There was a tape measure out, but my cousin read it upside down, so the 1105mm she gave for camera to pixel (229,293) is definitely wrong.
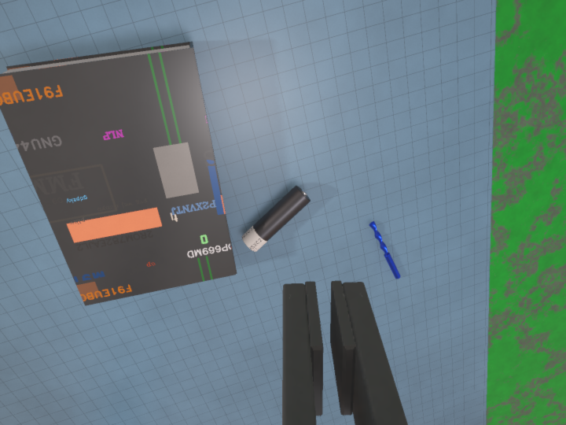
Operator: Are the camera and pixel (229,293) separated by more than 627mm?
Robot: No.
